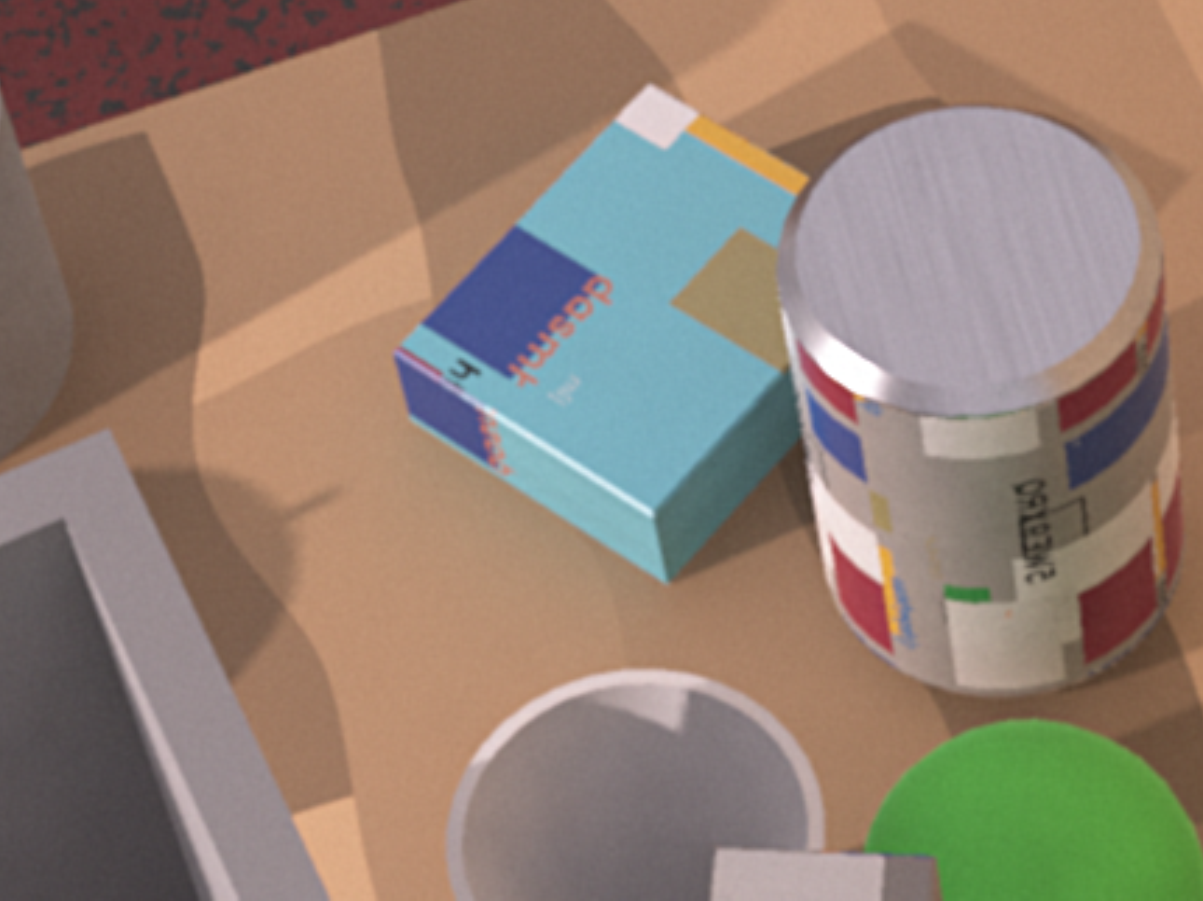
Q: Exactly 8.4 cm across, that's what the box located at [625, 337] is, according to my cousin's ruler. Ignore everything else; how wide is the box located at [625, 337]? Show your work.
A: Actual size: about 8.4 cm, as given
There's nothing to calculate: the width is 8.4 cm.
